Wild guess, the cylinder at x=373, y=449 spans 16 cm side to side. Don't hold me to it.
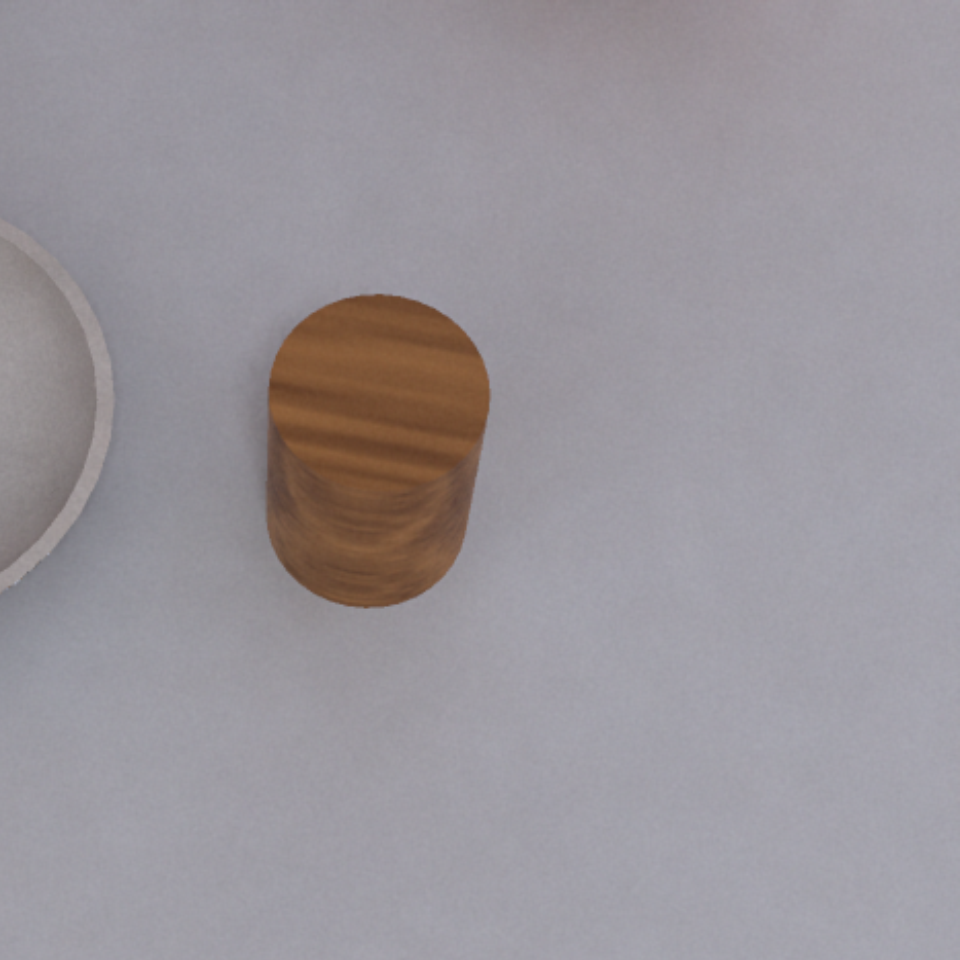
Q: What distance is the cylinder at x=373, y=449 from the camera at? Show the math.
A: Actual size: about 3.5 cm
Opposite edges: (267, 444), (479, 458)
Apparent size = sqrt((479 - 267)^2 + (458 - 444)^2) = 212 px
Focal length: about 2580 px
Depth = focal length * actual size / apparent size = 2580 * 3.5 / 212 = 42.6 cm
